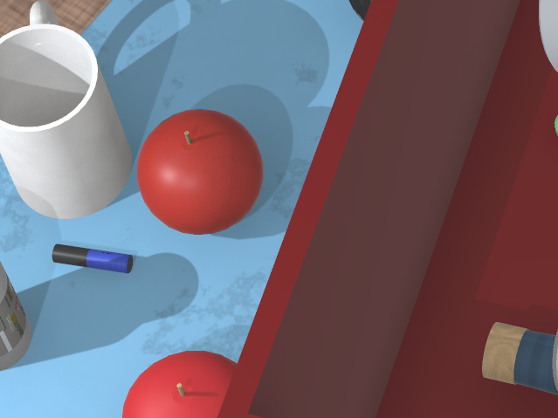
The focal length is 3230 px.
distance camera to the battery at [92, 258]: 1.78 m
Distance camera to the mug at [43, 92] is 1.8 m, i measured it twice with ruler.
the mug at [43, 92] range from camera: 1.8 m
